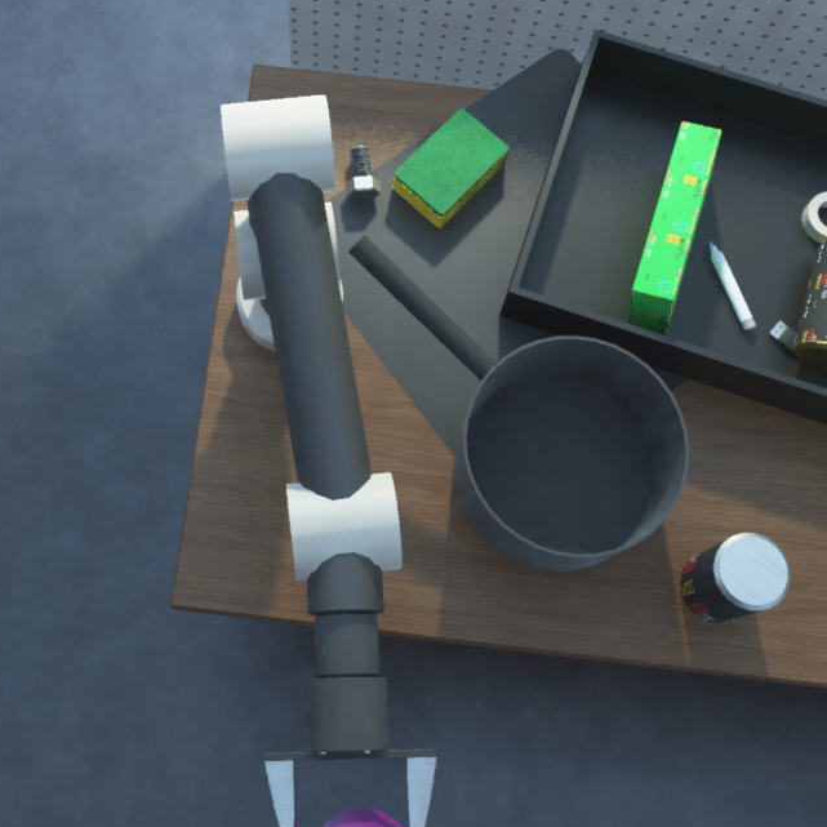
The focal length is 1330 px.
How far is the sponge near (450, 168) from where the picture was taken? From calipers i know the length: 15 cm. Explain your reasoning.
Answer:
True span ≈ 15.0 cm (given)
Edges: (413, 204), (488, 129)
Apparent span = √((488 - 413)² + (204 - 129)²) = 106 px
Distance = focal length · true span / apparent span = 1330 · 15.0 / 106 = 188.2 cm
